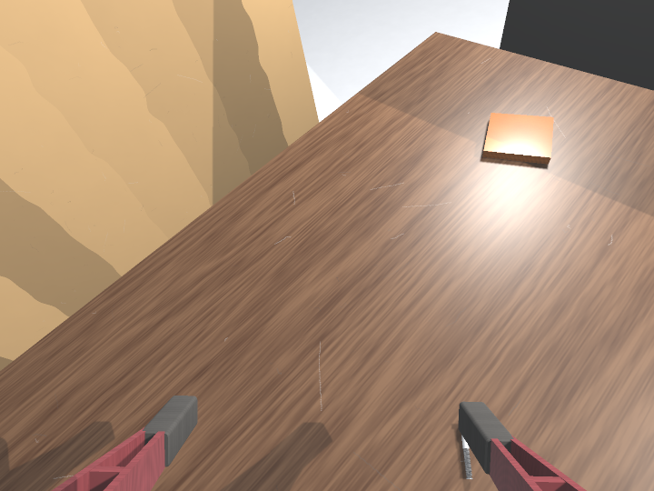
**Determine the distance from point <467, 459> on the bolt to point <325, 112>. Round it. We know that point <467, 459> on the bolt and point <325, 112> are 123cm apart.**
123cm

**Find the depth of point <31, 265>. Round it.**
45cm

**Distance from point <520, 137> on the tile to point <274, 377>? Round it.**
23cm

